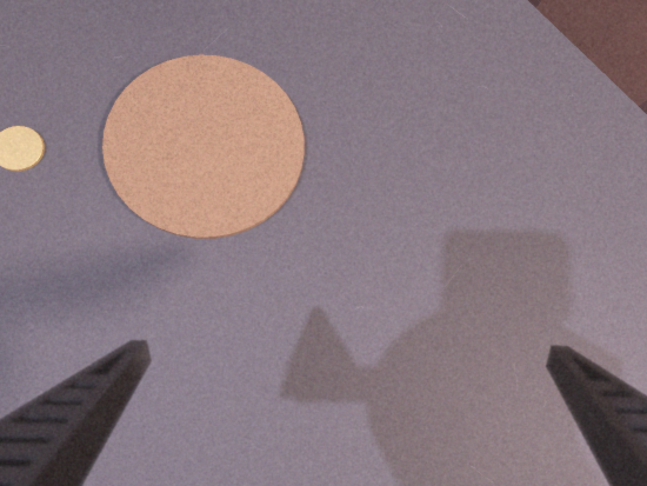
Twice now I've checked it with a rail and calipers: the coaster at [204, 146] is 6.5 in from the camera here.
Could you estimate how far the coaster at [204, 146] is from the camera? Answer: 6.5 in
